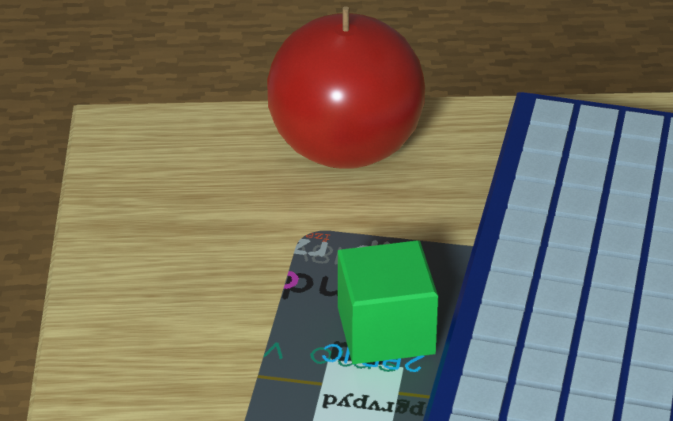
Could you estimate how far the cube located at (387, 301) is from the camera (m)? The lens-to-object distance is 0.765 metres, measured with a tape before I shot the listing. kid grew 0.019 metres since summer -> 0.765 metres.
